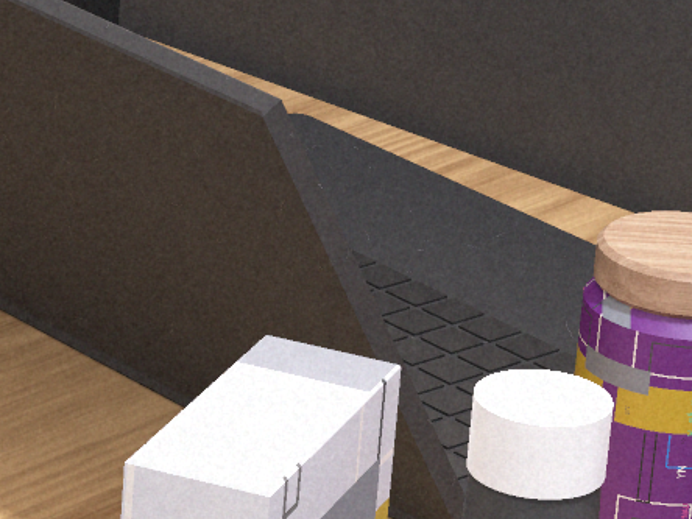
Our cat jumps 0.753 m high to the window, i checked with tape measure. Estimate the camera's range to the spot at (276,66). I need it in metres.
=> The camera is separated from the spot at (276,66) by 1.757 m.
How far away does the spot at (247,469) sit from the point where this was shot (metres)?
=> The z-distance from the camera to the spot at (247,469) is 0.955 m.
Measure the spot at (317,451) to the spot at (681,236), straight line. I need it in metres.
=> The straight-line distance between the spot at (317,451) and the spot at (681,236) is 0.35 m.
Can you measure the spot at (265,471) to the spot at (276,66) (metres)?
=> The segment joining the spot at (265,471) and the spot at (276,66) has a length of 0.813 m.
